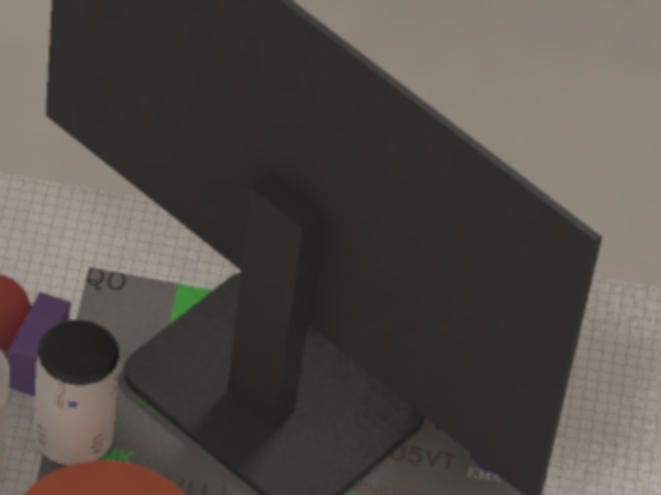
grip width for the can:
0.06 m
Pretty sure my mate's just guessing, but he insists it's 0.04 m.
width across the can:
0.06 m
